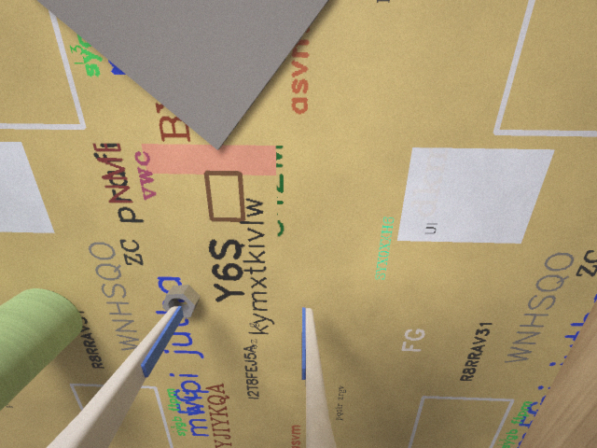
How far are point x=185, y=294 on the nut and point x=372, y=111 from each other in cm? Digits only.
10.4

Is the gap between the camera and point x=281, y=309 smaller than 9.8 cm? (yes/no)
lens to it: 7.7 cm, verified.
Yes

